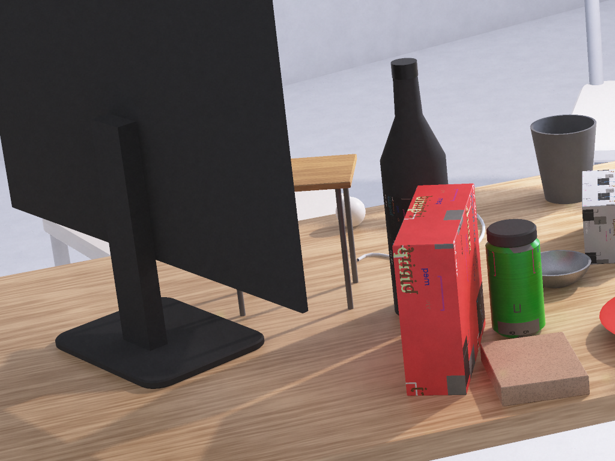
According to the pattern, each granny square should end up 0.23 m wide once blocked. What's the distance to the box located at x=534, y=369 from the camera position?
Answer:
2.07 m
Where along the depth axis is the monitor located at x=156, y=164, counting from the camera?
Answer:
2.18 m
